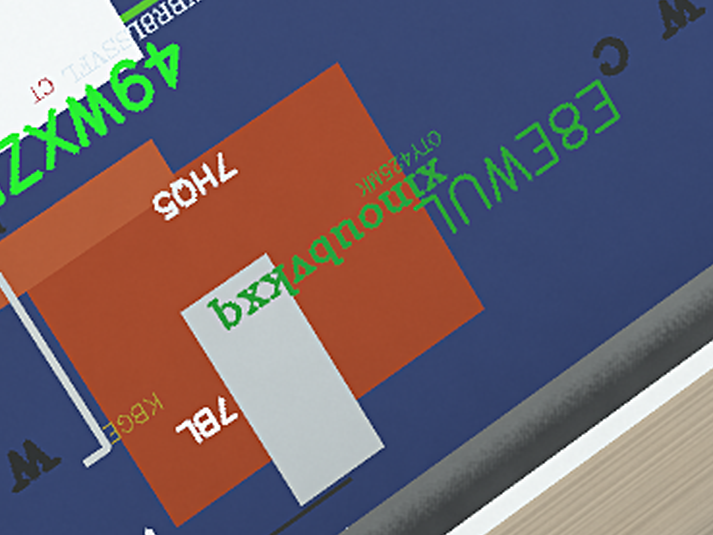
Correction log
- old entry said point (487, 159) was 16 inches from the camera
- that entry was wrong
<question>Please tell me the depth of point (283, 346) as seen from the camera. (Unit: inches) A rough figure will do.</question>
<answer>That's 27 inches.</answer>
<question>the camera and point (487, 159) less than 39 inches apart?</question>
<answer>Yep</answer>
